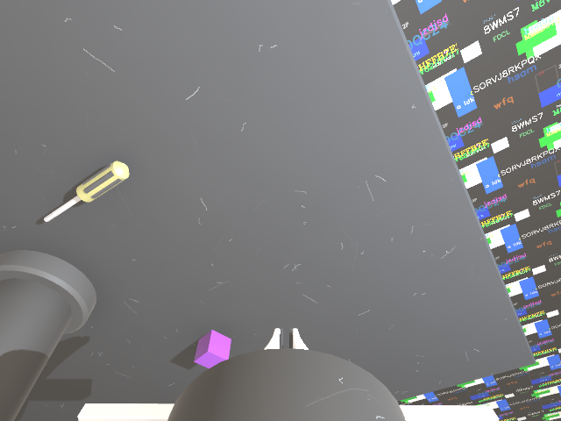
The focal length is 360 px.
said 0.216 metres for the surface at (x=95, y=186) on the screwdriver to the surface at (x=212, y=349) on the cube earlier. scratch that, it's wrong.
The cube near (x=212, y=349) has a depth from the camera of 0.336 metres.
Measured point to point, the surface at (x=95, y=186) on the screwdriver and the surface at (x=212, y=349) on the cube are 0.186 metres apart.
